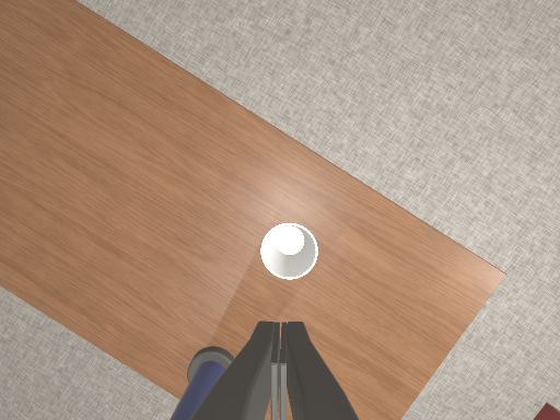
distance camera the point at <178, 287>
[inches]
roughly 20.2 inches
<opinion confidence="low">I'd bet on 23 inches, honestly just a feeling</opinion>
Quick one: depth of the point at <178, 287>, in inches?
roughly 20.2 inches
